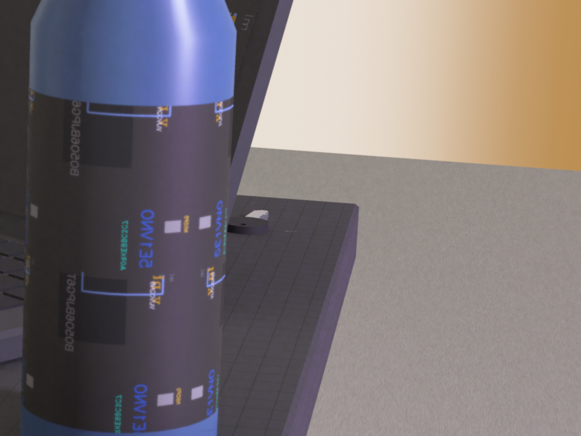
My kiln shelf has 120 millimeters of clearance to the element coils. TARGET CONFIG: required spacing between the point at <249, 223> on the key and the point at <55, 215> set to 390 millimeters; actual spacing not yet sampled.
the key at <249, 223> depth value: 819 millimeters.
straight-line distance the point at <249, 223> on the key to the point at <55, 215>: 332 millimeters.
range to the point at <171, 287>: 493 millimeters.
